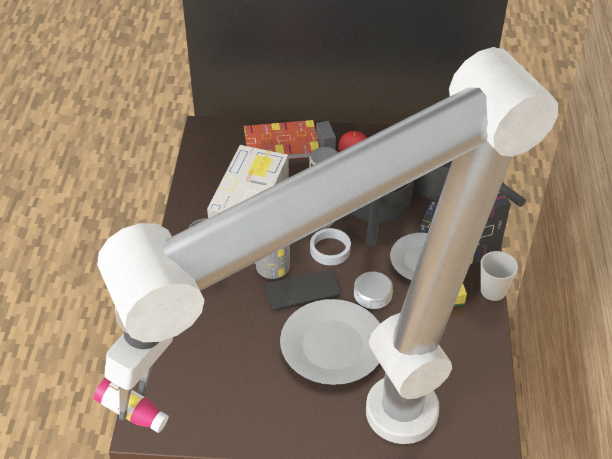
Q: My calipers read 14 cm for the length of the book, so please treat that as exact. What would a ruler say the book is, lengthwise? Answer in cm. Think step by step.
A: Actual span ≈ 14.0 cm (your figure)
Answer: 14.0 cm
